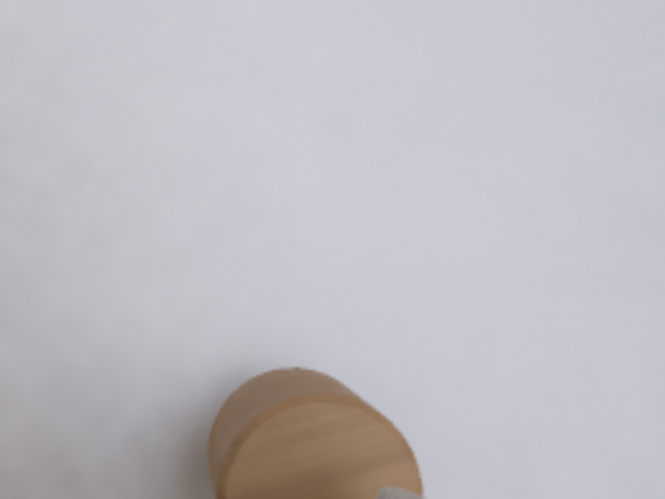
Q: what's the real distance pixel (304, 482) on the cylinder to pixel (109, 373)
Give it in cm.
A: 5.4 centimetres
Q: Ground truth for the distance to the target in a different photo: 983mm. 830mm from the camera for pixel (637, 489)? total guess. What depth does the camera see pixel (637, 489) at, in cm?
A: 21.1 centimetres
